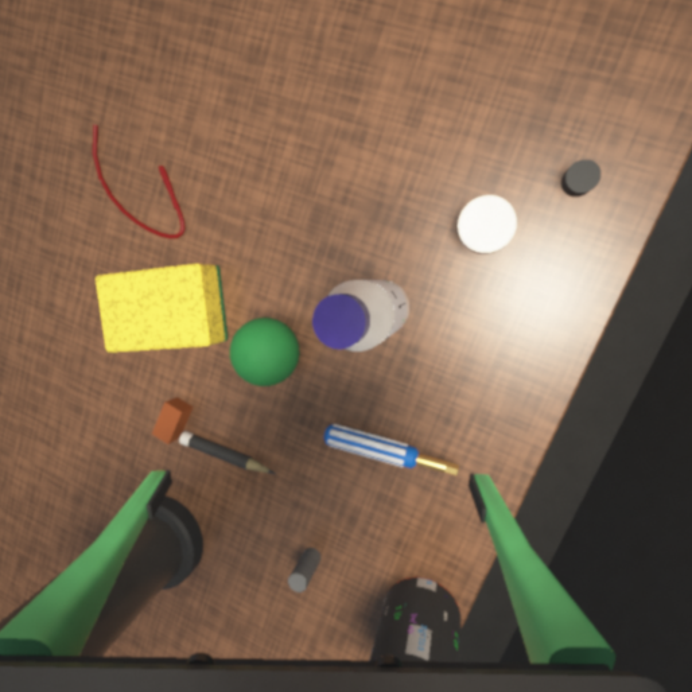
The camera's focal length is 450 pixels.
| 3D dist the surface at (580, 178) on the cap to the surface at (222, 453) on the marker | 361 mm |
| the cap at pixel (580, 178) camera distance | 306 mm |
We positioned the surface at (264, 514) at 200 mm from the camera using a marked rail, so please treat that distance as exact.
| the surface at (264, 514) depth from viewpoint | 200 mm |
